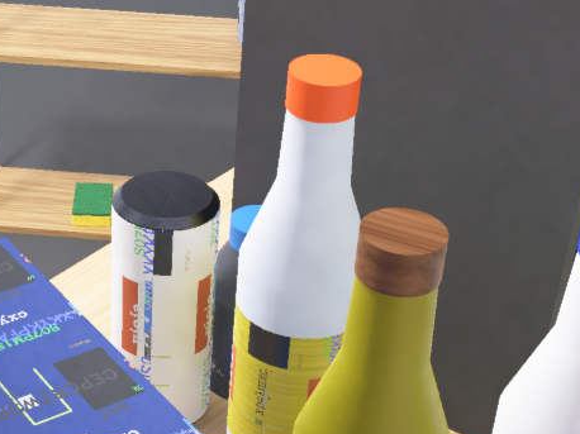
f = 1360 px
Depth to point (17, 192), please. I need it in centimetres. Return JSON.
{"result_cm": 209.3}
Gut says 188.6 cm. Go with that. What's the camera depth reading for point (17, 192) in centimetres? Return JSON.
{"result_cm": 209.3}
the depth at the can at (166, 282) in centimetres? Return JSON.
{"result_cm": 66}
